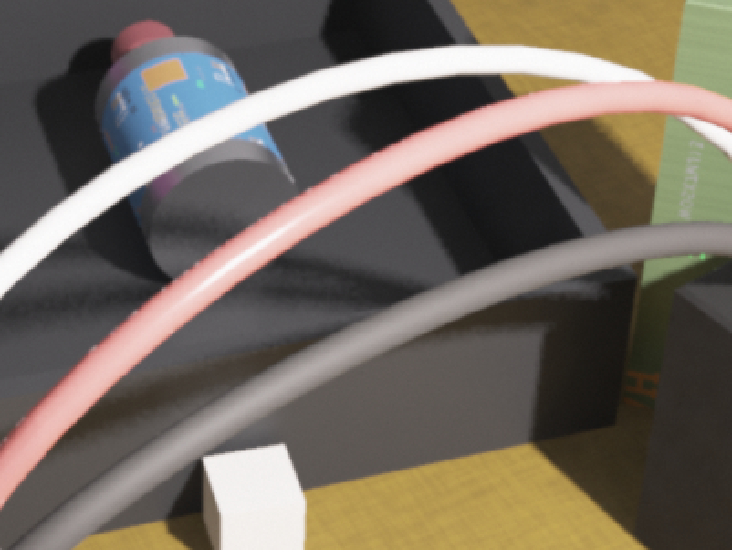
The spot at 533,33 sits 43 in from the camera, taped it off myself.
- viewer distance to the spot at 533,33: 43 in
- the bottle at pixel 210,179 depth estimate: 35 in
